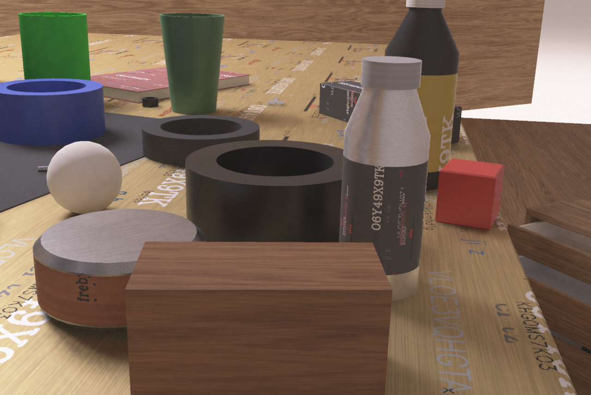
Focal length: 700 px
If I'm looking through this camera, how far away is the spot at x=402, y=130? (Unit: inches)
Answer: around 13.5 inches
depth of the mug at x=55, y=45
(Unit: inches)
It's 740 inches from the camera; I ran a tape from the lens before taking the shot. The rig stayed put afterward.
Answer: About 33.1 inches, going by the photo. Is 740 inches a typo?
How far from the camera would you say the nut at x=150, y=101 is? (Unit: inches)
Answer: around 34.1 inches
